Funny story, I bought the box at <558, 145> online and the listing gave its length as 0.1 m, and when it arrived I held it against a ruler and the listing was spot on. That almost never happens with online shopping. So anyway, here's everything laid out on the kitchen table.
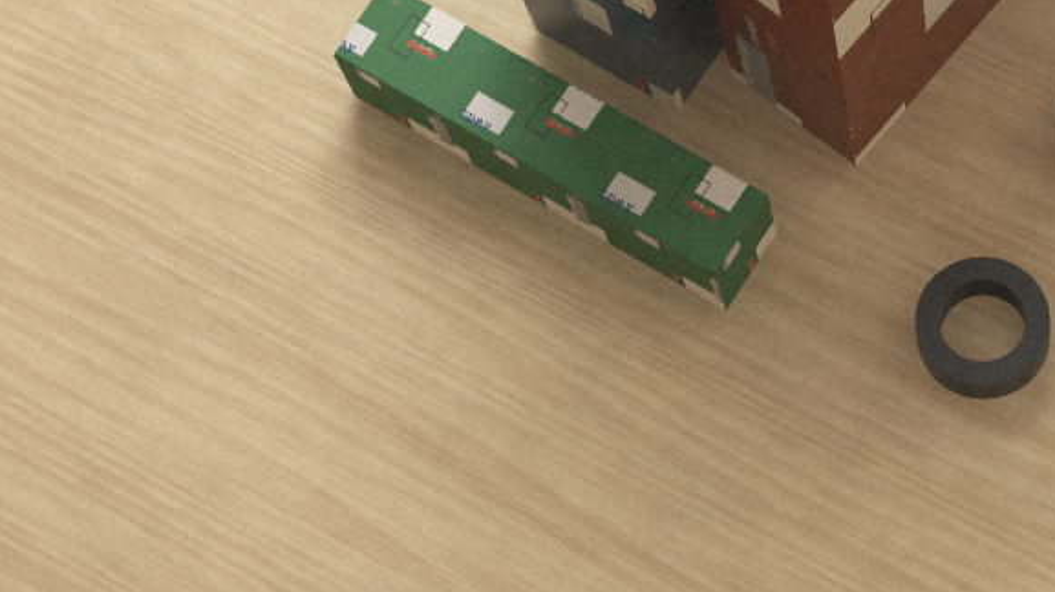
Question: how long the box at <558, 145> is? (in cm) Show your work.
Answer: Actual size ≈ 10.0 cm (from the question)
There's nothing to calculate: the length is 10.0 cm.
